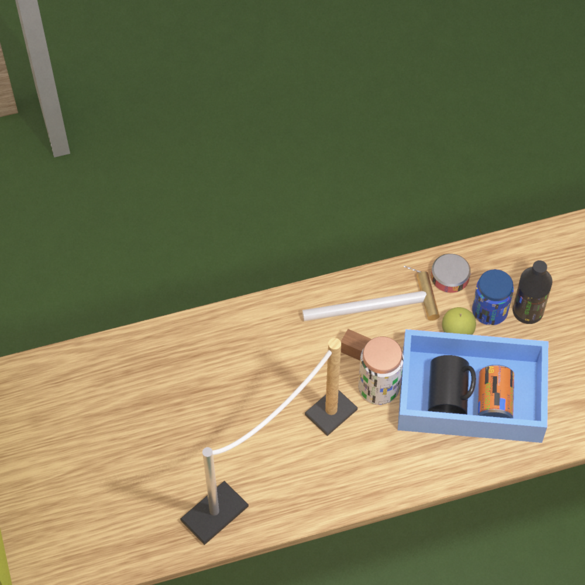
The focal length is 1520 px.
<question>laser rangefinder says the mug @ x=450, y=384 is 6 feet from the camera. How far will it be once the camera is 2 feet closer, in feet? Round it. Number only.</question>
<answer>4</answer>
